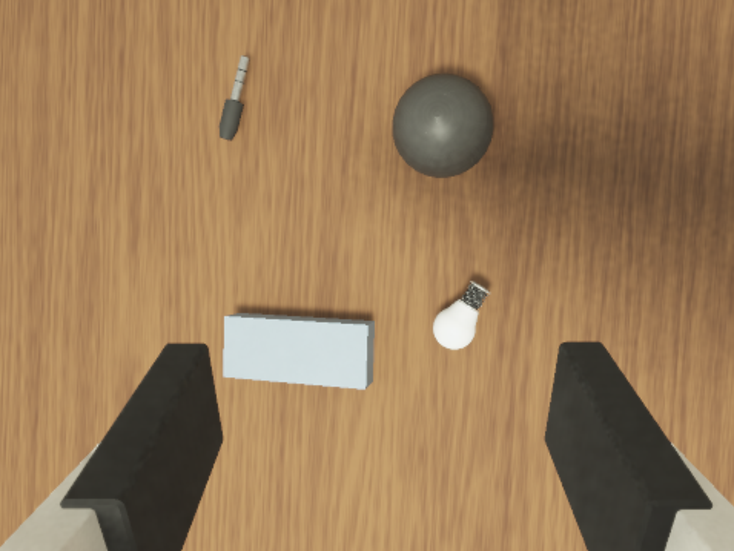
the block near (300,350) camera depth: 33.6 centimetres
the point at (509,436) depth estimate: 32.9 centimetres
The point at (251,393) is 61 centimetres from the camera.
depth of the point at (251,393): 61 centimetres
